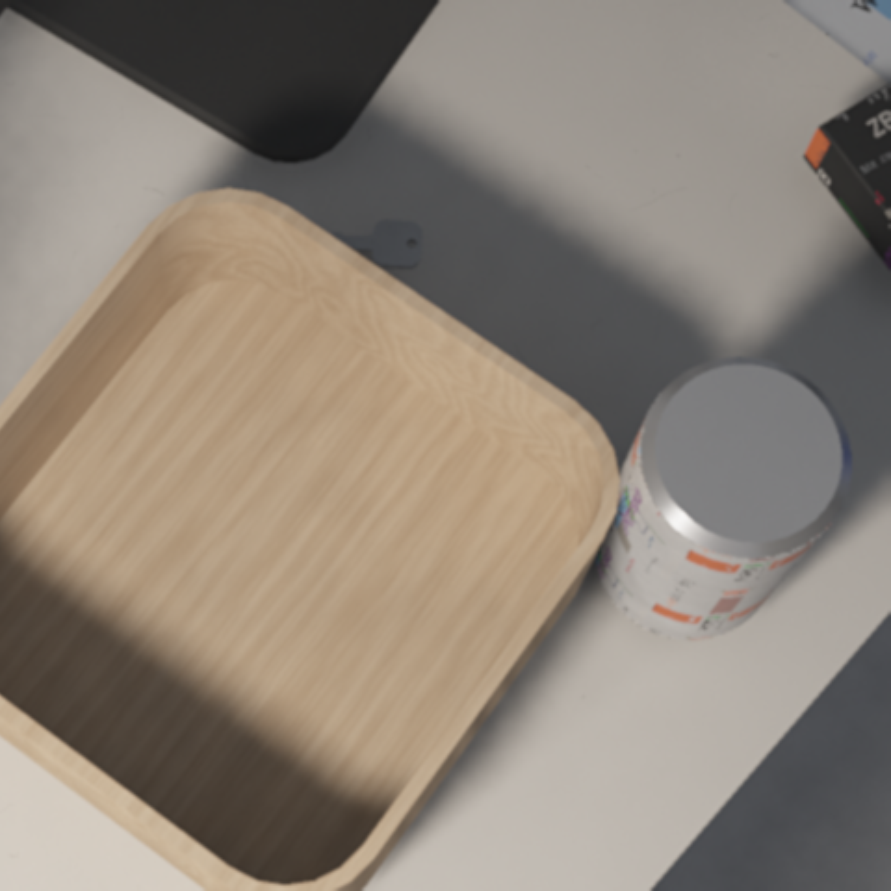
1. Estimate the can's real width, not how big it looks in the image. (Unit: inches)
2.4
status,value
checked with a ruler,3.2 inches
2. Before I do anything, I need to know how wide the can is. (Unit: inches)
3.2
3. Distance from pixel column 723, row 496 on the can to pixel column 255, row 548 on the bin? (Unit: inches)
9.8
